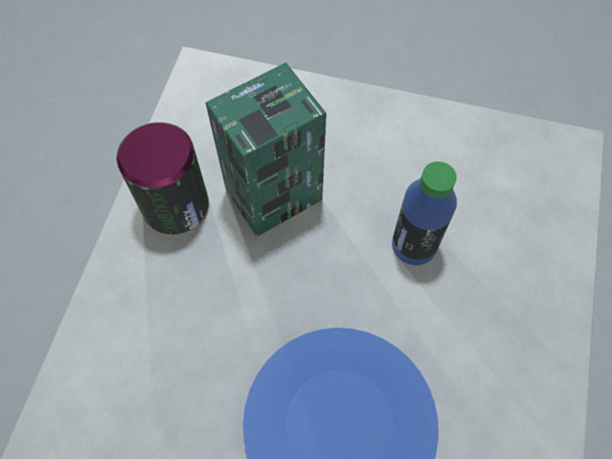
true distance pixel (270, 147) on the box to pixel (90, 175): 1.069 m.
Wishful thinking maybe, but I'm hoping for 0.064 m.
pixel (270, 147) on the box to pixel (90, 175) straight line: 1.069 m.
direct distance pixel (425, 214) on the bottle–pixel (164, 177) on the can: 0.243 m.
